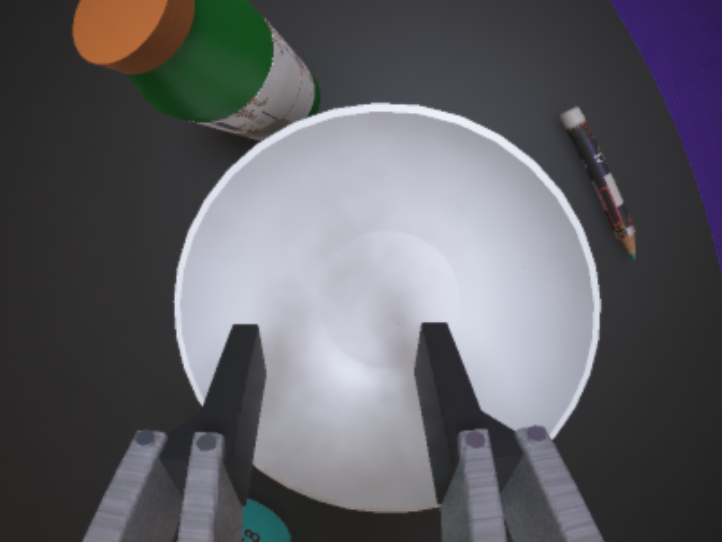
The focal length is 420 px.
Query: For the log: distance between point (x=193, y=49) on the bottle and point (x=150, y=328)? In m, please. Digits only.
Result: 0.195
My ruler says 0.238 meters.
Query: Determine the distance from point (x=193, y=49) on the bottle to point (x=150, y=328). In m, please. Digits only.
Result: 0.238
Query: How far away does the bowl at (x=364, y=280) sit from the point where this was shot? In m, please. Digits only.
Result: 0.263
